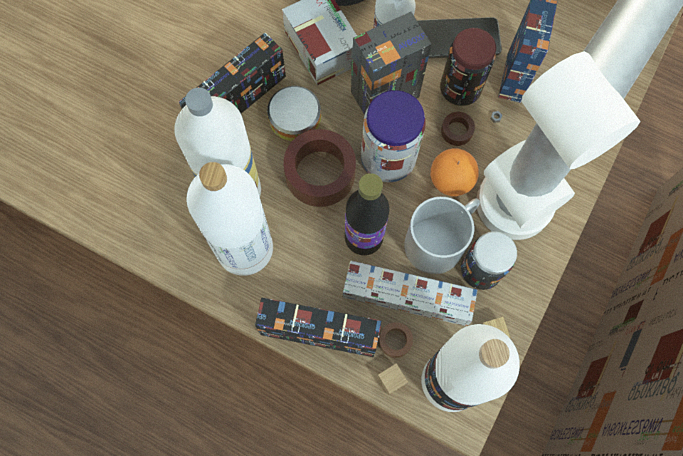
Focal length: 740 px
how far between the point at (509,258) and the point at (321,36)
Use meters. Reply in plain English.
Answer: In the real scene, the point at (509,258) and the point at (321,36) are separated by 0.459 metres, point to point.
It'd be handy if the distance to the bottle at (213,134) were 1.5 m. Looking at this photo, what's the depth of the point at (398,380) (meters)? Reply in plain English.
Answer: The camera is separated from the point at (398,380) by 1.047 metres.
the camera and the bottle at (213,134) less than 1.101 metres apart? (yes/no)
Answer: yes
